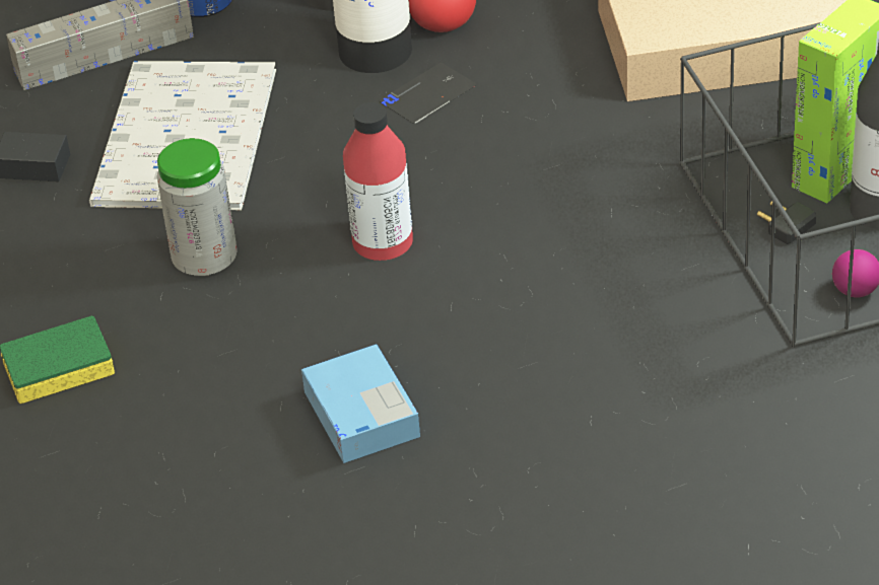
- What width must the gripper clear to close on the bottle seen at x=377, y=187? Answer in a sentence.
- I'd estimate 0.06 m.
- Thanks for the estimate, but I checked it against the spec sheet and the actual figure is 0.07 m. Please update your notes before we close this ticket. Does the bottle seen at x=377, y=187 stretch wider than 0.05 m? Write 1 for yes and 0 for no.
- 1
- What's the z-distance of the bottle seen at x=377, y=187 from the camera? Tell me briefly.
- Depth: 2.81 m.
